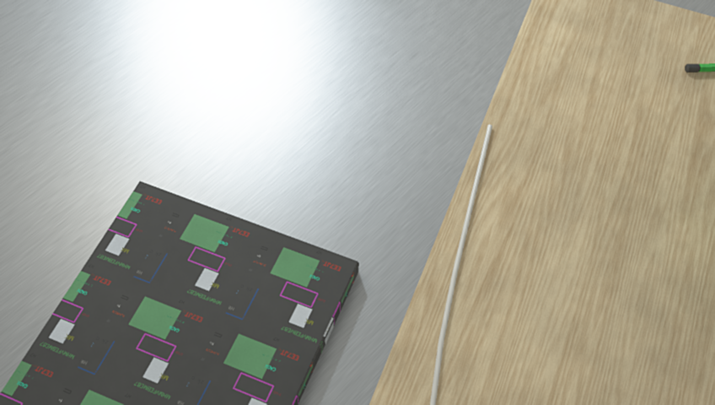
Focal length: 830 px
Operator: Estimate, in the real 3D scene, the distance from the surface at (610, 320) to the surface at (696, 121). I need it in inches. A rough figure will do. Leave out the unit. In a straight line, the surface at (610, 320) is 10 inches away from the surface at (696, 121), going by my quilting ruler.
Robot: 10
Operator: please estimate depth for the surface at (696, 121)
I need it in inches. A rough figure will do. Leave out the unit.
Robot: 33
